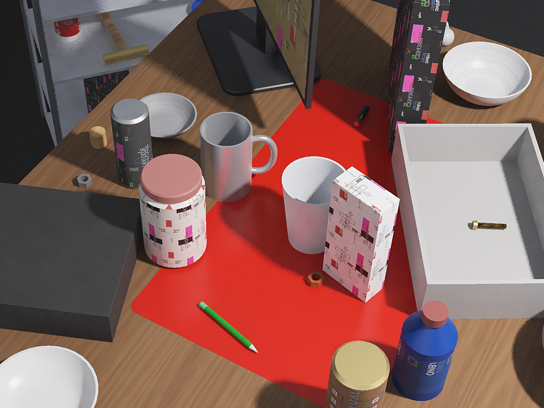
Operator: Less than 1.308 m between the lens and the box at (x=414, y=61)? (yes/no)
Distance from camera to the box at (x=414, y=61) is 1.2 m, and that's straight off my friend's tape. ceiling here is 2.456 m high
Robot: Yes.
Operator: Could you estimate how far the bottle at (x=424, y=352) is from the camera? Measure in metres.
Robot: About 0.989 m.
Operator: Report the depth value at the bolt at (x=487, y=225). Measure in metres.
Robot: About 1.218 m.
